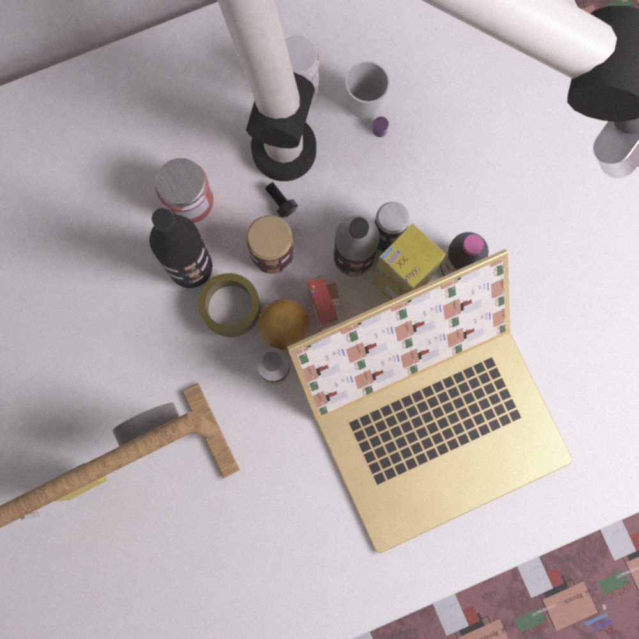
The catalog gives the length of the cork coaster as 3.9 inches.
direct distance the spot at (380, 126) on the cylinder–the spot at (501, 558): 29.5 inches
